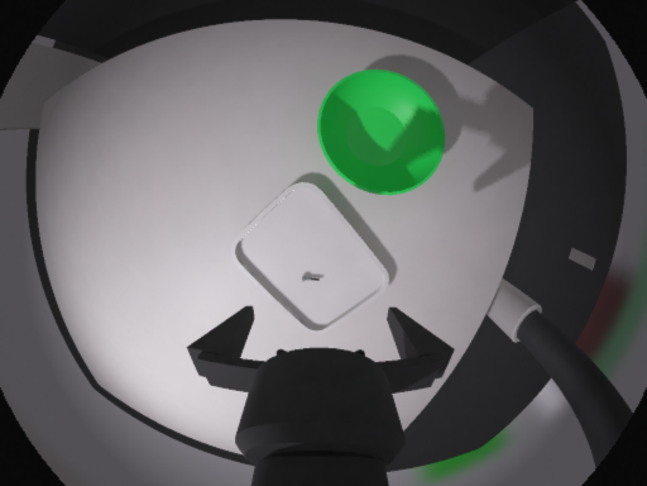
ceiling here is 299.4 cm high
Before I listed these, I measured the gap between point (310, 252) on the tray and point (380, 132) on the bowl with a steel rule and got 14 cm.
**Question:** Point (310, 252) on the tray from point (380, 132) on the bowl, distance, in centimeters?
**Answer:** 14 cm.

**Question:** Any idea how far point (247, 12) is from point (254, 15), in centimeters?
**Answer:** 2.2 cm.

